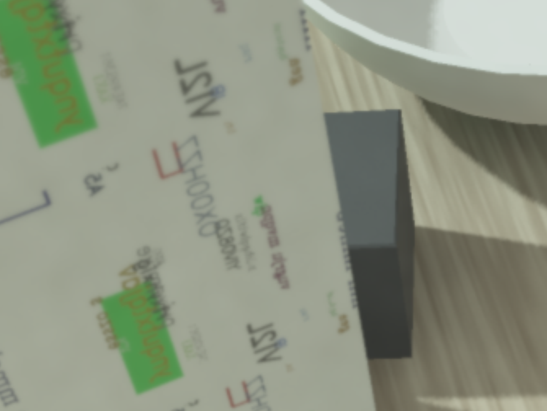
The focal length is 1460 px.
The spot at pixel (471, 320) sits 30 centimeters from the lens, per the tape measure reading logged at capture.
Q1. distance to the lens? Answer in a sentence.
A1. That's 30 centimeters.

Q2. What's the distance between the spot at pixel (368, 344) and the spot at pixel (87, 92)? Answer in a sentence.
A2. I get 15 centimeters.

